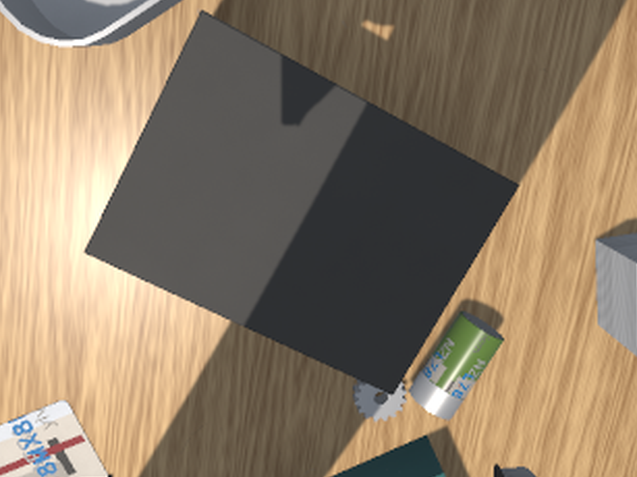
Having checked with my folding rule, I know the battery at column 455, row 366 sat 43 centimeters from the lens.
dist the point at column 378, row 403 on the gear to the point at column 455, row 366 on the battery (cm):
5.7
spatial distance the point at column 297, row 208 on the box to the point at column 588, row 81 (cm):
20.5
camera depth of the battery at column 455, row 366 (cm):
43
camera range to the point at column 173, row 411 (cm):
45.3
